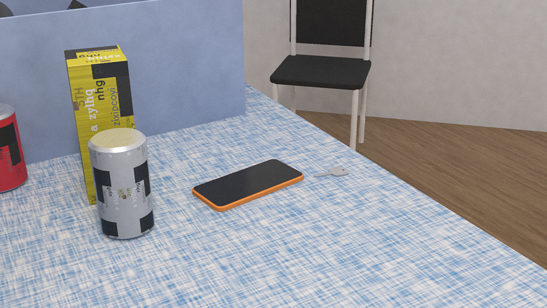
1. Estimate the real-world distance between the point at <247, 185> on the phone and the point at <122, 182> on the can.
7.8 in
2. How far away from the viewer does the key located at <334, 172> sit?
34.5 in
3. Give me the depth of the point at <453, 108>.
136.2 in
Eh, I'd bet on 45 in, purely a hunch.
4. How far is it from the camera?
136.2 in
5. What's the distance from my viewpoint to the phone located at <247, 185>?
32.8 in
